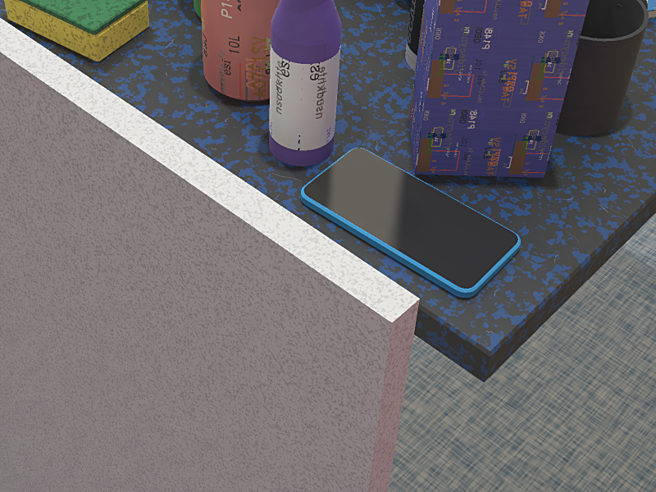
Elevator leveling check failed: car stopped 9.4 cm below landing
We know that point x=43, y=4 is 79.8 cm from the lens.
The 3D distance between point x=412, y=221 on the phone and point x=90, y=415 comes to 27.6 cm.
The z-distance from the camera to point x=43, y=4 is 79.8 cm.
